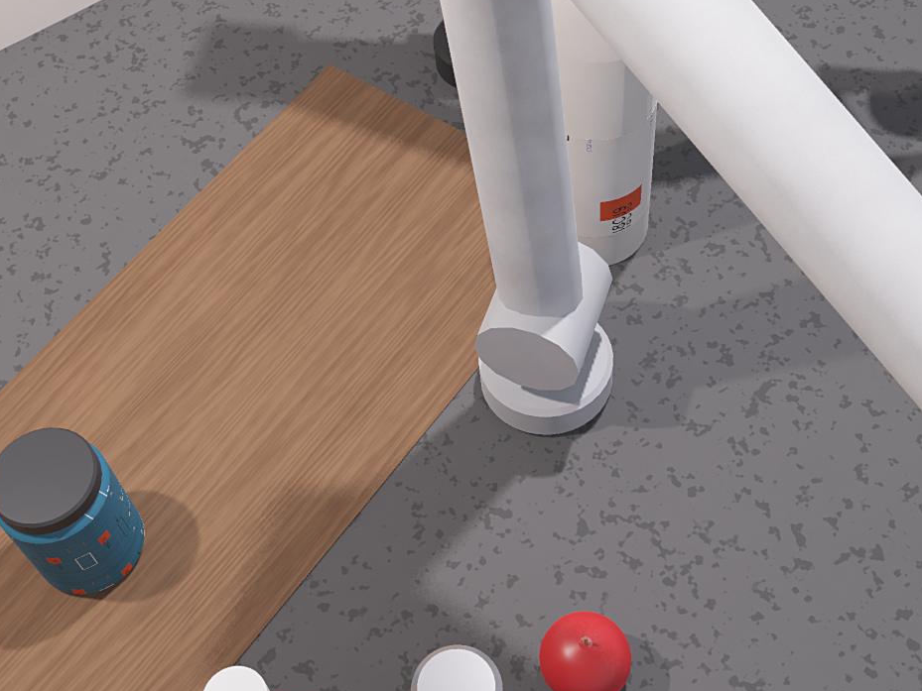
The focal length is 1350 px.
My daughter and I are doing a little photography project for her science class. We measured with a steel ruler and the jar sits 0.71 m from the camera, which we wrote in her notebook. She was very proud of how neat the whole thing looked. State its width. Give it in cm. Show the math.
Depth = 71.0 cm (from the question)
Edges: (15, 542), (116, 478)
Apparent span = √((116 − 15)² + (542 − 478)²) = 120 px
True span = depth × apparent span / focal length = 71.0 × 120 / 1350 = 6.3 cm
